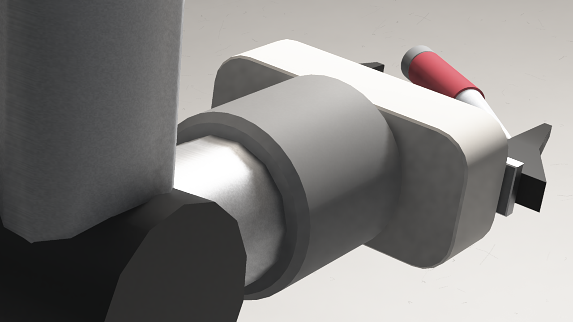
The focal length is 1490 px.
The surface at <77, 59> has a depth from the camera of 15.5 inches.
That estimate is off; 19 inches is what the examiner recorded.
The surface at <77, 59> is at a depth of 19 inches.
